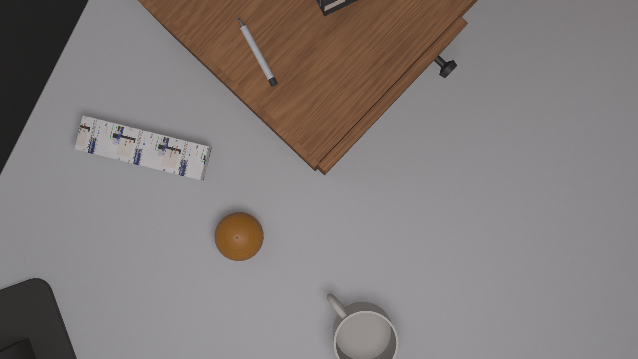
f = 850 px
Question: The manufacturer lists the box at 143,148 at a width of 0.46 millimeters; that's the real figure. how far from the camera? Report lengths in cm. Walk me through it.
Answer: 0.46 millimeters can't be right, so I'll go by the picture.
Physical span ≈ 5.1 cm
Edges: (138, 165), (147, 131)
Span in pixels = sqrt((147 - 138)^2 + (165 - 131)^2) = 35 px
Depth = focal length * physical span / span in pixels = 850 * 5.1 / 35 = 123.9 cm
